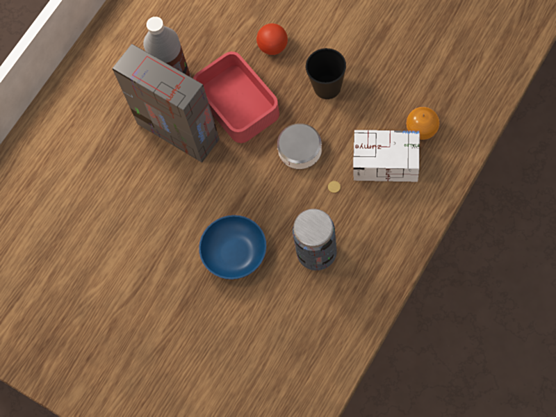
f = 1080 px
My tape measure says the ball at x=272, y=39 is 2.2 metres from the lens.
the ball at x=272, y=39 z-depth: 2.2 metres
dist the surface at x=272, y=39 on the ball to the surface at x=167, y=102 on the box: 0.3 metres
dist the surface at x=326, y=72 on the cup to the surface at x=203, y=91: 0.3 metres
